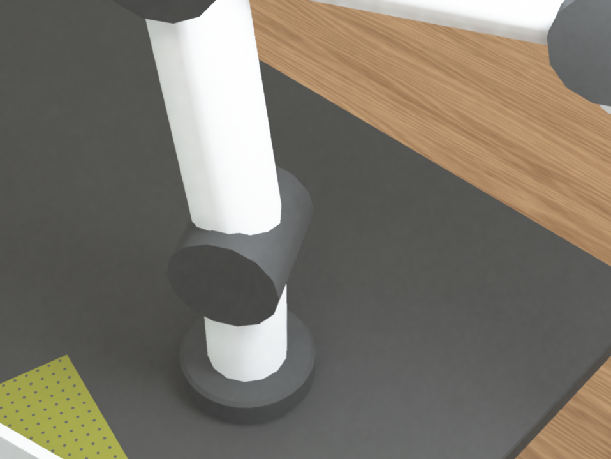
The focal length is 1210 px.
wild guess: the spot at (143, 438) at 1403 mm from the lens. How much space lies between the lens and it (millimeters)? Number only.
1175

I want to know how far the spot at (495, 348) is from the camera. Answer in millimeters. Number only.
1254

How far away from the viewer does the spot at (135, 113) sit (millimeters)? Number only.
1510

